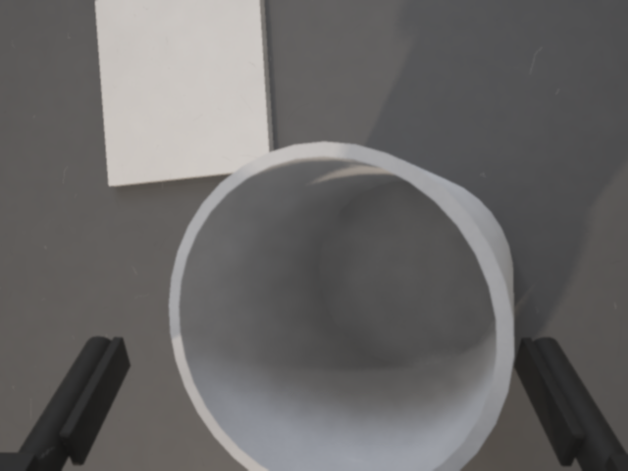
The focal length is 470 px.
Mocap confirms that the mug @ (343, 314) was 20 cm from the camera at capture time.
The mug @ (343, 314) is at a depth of 20 cm.
